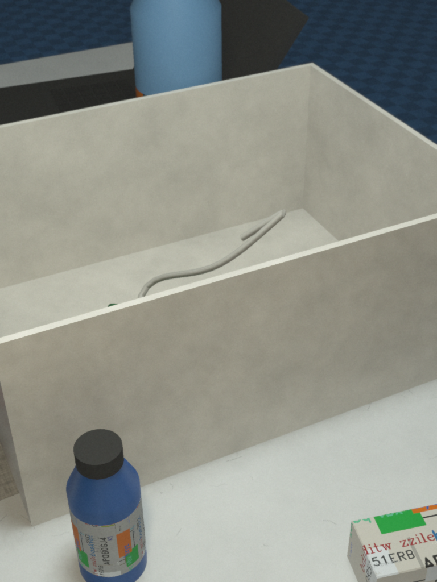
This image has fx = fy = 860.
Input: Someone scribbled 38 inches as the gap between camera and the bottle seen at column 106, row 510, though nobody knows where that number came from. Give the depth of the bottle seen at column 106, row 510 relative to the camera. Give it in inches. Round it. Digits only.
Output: 21
